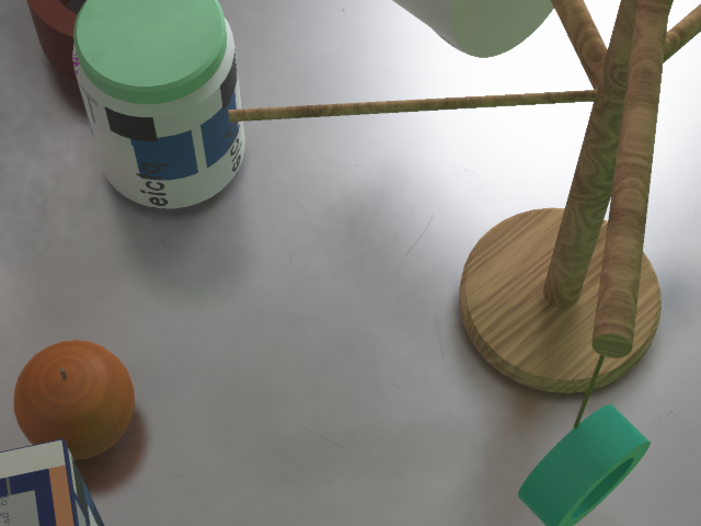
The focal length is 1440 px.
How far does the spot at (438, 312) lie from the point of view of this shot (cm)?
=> That's 81cm.
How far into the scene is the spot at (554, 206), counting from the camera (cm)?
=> 84.3cm from the camera.
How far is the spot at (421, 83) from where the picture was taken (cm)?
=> Somewhere near 88.3cm.
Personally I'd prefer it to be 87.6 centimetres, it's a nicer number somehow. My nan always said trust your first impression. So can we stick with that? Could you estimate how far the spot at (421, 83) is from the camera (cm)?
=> About 88.3cm from the camera.
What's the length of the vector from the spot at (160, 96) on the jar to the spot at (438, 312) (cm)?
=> roughly 19.8cm
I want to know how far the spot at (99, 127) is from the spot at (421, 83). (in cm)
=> Around 20.9cm.
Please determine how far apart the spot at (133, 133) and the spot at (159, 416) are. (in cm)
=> That's roughly 15.3cm.
